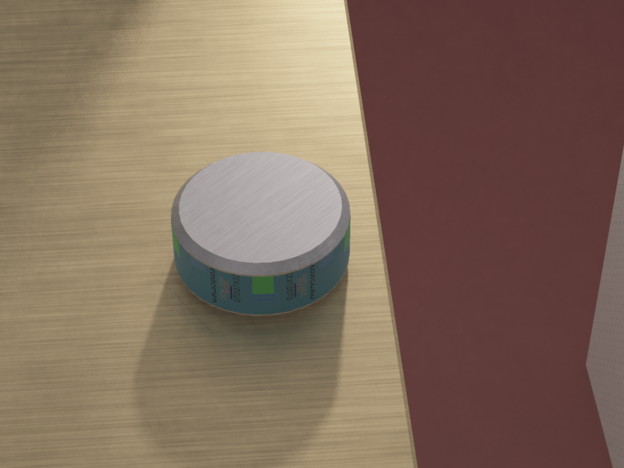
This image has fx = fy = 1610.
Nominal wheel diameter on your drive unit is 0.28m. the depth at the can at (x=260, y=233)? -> The depth is 0.744m.
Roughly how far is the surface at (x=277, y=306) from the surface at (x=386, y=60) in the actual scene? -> 1.516m or so.
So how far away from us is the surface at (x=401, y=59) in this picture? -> 2.232m.
